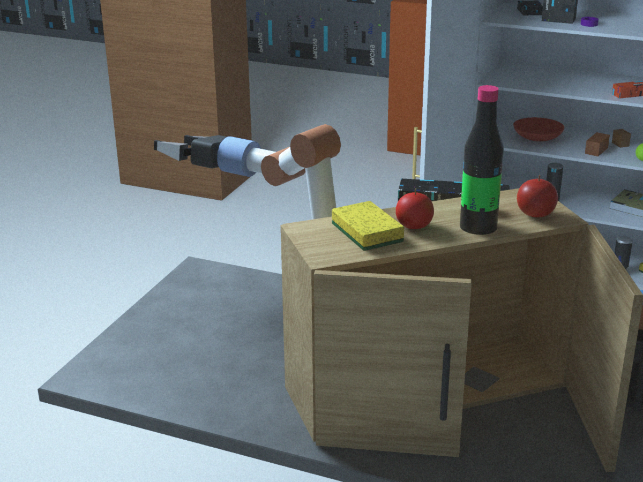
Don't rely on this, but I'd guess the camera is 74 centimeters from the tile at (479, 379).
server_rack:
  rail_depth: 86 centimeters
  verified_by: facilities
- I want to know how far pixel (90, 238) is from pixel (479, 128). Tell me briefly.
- It comes to 246 centimeters.
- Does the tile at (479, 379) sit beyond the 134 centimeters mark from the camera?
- yep
